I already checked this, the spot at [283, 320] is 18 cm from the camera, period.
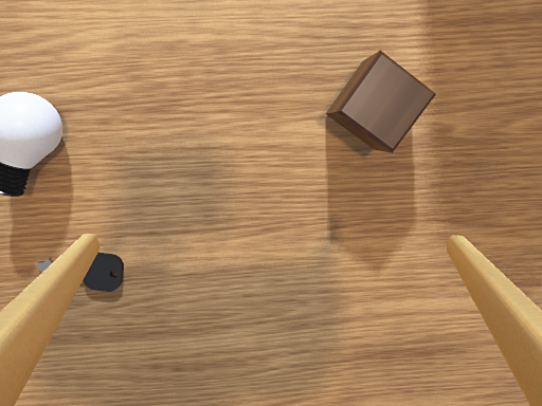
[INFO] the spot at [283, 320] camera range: 18 cm
